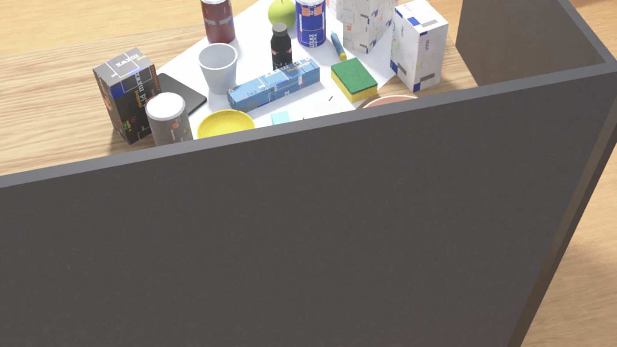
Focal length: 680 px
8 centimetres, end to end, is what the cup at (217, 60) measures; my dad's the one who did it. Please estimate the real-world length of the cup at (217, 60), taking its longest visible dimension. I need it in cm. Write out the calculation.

Actual span = 8.0 cm (given)
So the length is 8.0 cm.
